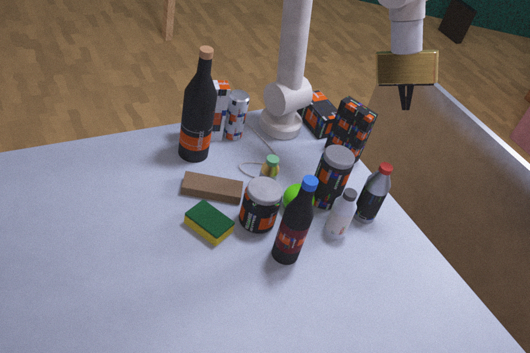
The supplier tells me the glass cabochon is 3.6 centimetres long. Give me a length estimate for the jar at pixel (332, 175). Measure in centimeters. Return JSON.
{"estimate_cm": 16}
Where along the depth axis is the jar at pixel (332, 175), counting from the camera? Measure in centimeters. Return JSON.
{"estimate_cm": 119}
